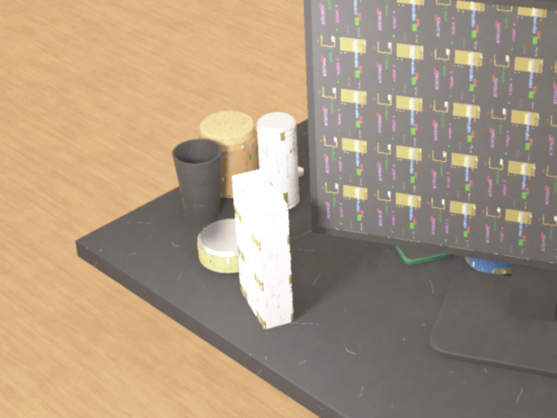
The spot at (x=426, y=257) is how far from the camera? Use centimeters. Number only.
172
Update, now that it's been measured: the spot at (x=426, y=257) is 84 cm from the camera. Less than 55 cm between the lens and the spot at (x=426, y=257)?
No.
